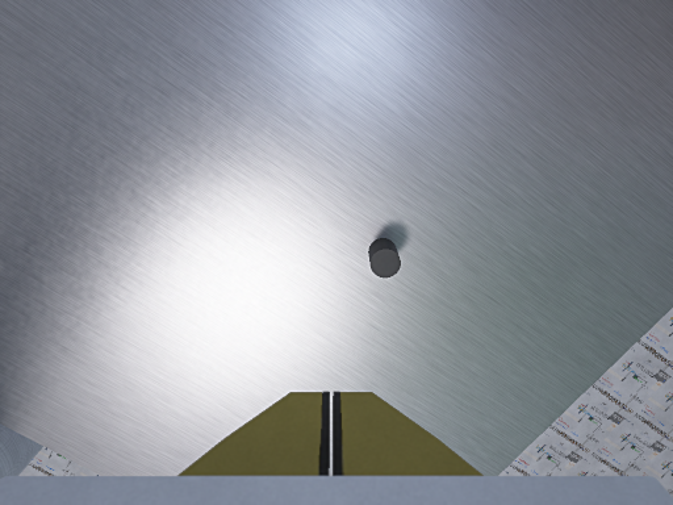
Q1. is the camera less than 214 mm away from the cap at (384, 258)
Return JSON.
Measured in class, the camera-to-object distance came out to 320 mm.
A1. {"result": false}

